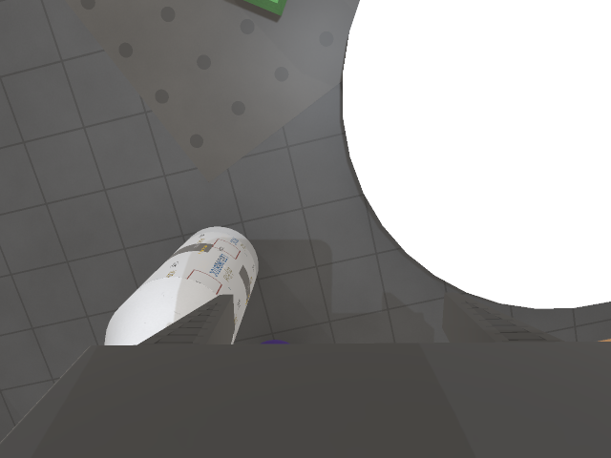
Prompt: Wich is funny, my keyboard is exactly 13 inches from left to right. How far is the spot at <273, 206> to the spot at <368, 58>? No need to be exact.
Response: That's roughly 4 inches.

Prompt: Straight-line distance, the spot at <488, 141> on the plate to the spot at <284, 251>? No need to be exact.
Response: About 6 inches.

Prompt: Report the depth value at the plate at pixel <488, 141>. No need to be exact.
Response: About 11 inches.

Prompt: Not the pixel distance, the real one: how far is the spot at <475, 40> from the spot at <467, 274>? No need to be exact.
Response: I'd say 5 inches.

